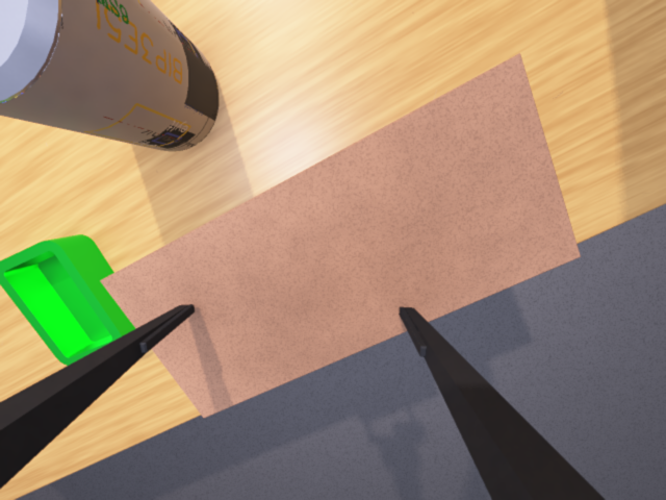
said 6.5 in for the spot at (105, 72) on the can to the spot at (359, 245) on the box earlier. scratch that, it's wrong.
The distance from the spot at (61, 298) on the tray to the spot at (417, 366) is 49.3 in.
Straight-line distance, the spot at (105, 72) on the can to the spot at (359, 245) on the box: 4.7 in.
